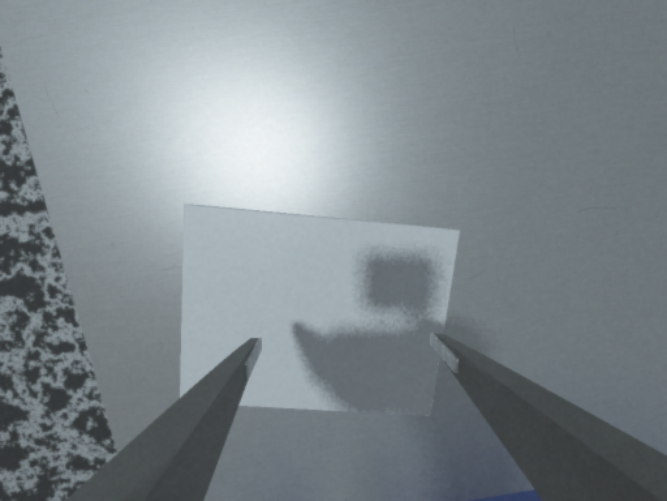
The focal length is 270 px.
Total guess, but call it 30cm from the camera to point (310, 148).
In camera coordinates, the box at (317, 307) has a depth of 20.8cm.
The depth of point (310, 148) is 22.8cm.
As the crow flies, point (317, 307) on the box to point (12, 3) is 32.3cm.
